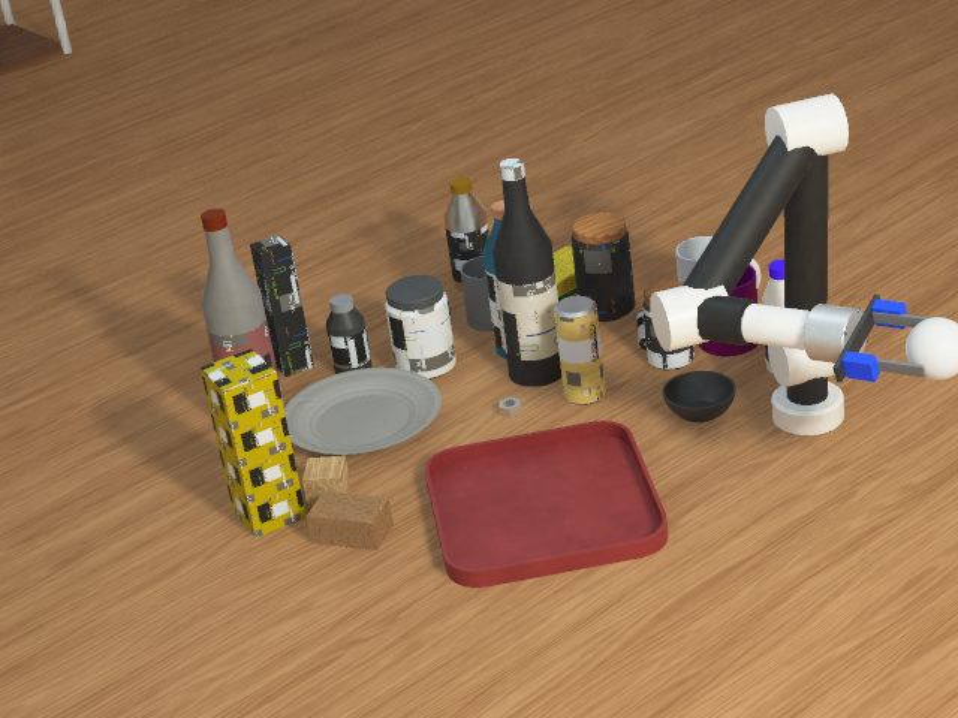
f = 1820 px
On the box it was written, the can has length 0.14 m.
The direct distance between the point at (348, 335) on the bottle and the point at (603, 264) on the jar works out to 0.35 m.
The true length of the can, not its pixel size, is 0.14 m.
